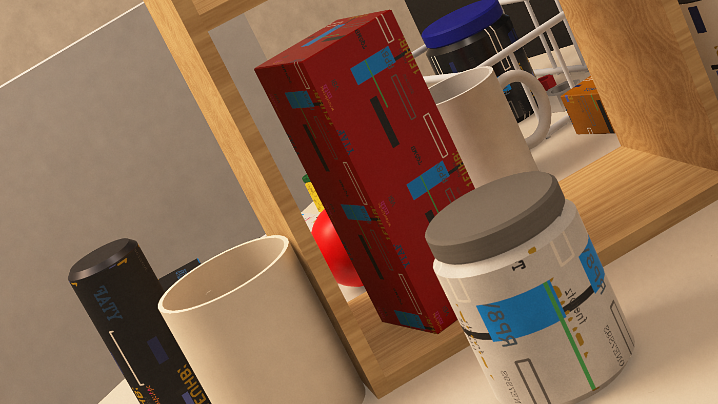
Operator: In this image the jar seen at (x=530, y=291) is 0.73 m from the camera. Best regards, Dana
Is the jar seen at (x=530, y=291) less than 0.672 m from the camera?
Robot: No.
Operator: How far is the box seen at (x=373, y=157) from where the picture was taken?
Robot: 0.879 m.
